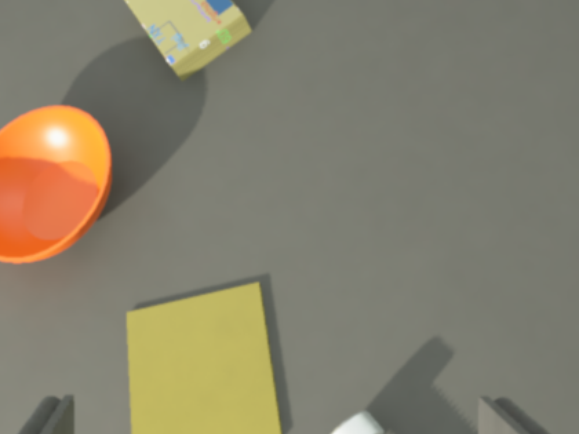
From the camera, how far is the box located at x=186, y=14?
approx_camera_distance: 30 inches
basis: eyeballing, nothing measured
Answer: around 21.3 inches
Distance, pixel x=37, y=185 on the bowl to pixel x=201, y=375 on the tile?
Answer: around 8.6 inches
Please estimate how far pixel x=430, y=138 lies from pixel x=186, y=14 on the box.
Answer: around 8.6 inches
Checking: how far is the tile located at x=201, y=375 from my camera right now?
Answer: around 17.4 inches
